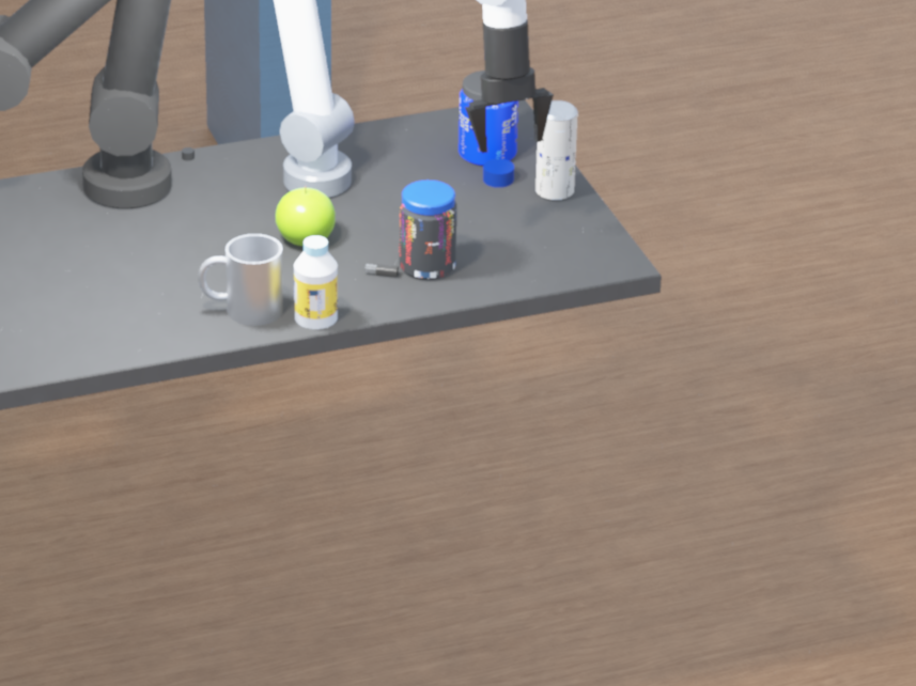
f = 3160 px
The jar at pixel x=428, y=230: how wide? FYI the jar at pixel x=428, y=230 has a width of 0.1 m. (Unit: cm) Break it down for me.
Real size = 10.0 cm (your figure)
No estimate is needed, so the answer is 10.0 cm.
